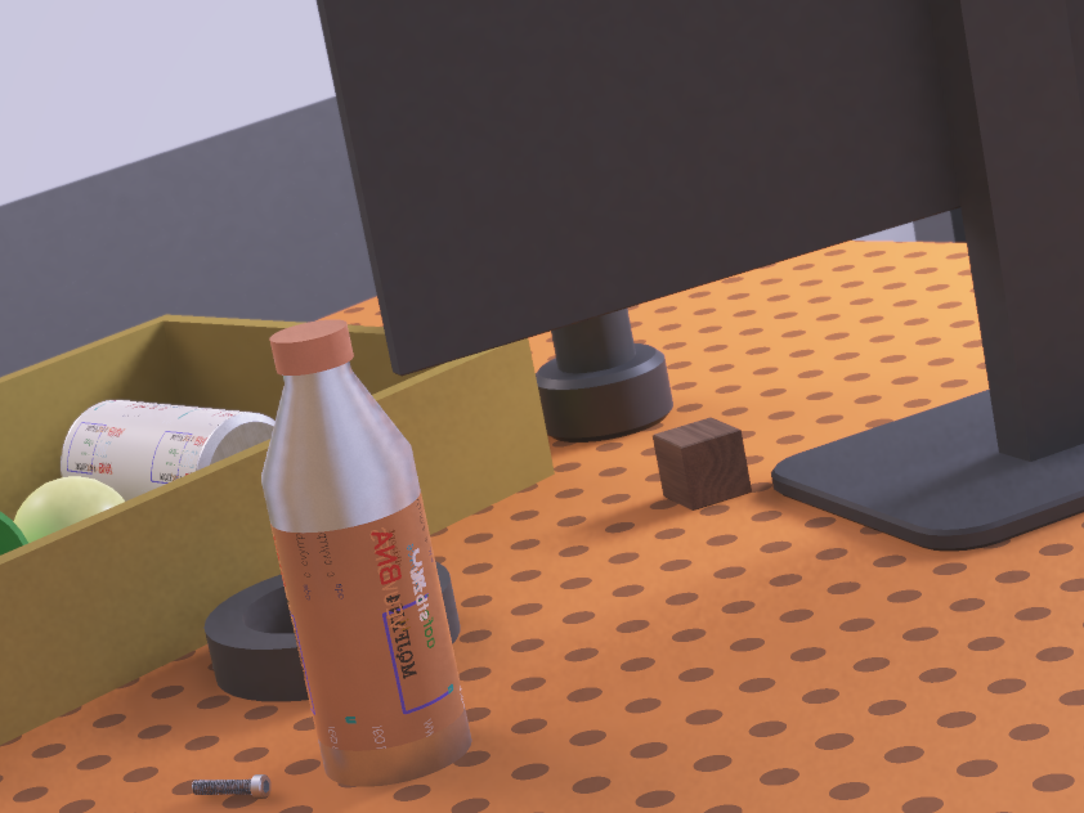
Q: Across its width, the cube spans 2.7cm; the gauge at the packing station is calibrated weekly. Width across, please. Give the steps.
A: True size = 2.7 cm (from the question)
No estimate is needed, so the answer is 2.7 cm.
